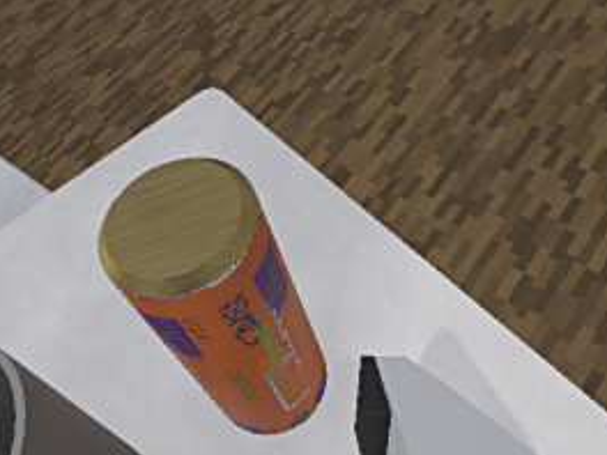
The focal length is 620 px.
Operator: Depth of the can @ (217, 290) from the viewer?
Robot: About 7.1 inches
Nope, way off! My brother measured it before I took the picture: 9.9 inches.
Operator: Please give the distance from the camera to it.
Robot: 9.9 inches
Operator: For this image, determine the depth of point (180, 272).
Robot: About 9.6 inches
